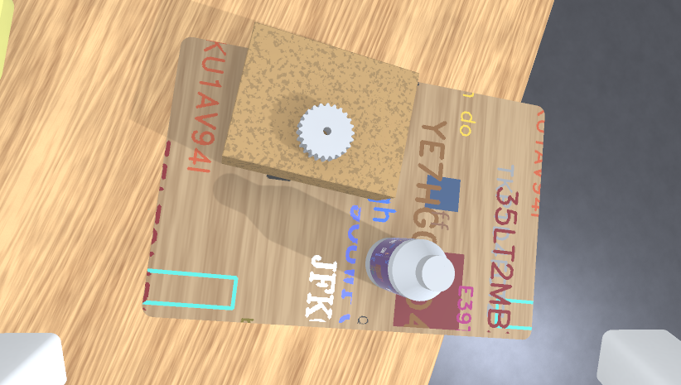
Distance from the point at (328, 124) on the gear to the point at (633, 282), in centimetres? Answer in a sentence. Taking depth into account, the point at (328, 124) on the gear and the point at (633, 282) are 140.6 cm apart.
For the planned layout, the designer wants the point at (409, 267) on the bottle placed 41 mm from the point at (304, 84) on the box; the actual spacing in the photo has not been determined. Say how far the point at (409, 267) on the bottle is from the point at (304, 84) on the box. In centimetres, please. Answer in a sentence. Measured point to point, the point at (409, 267) on the bottle and the point at (304, 84) on the box are 19.2 cm apart.
